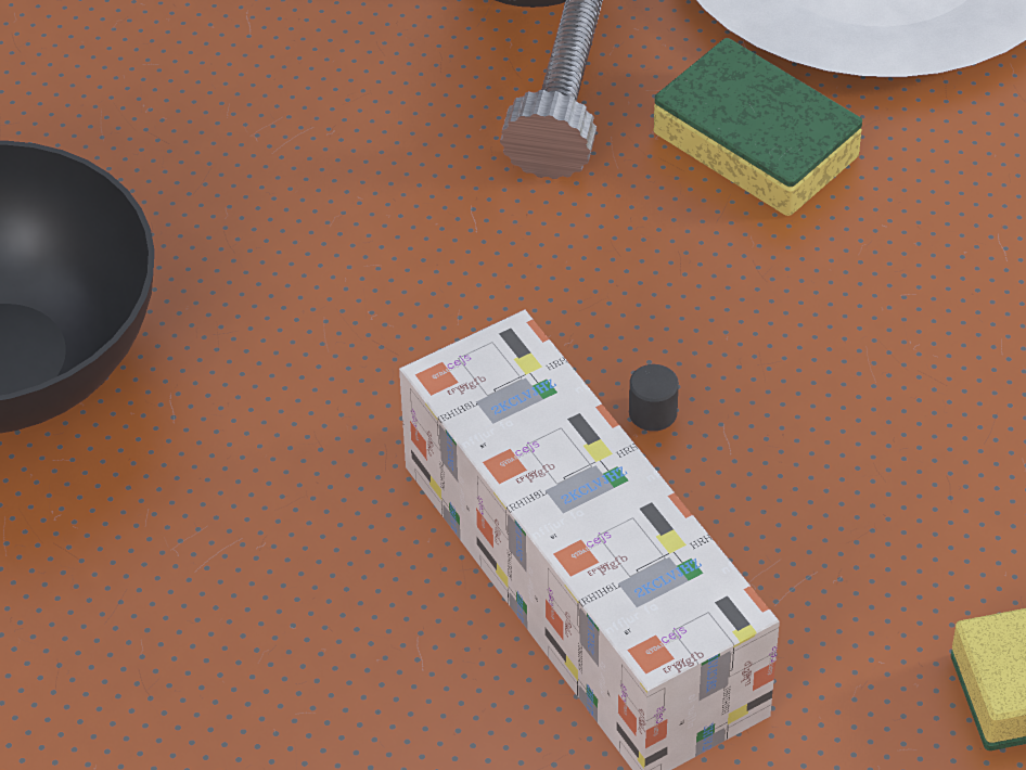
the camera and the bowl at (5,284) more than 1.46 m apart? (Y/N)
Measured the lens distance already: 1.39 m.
N
